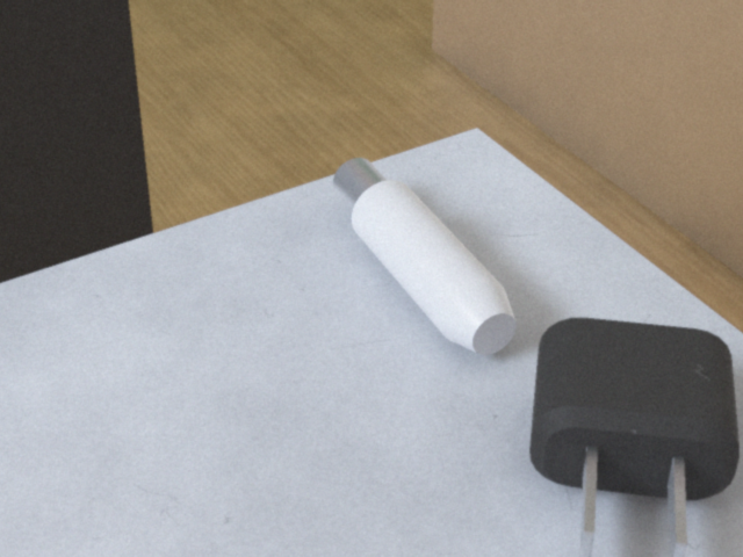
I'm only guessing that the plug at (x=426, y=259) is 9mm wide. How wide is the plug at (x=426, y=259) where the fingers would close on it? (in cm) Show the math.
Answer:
Depth ≈ 25.0 cm
Edges: (397, 280), (448, 231)
Span in pixels = √((448 - 397)² + (280 - 231)²) = 71 px
Focal length ≈ 1380 px
Actual span = depth × span in pixels / focal length = 25.0 × 71 / 1380 = 1.3 cm
